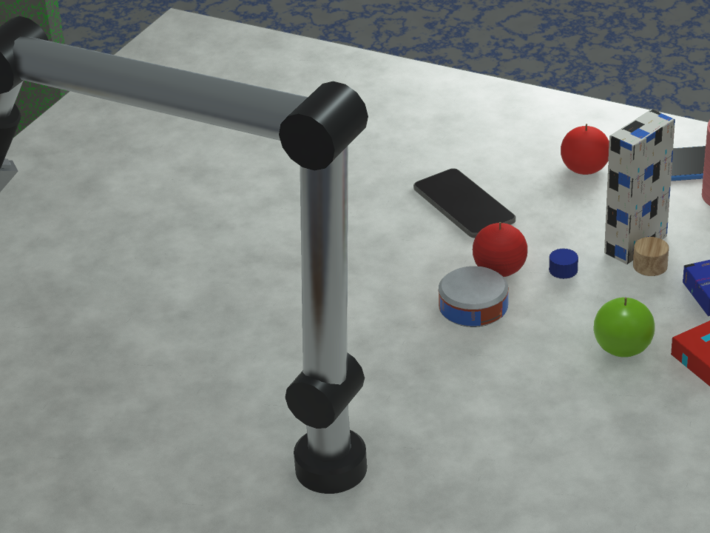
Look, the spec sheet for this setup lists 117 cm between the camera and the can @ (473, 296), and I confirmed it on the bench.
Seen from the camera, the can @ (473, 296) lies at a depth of 117 cm.
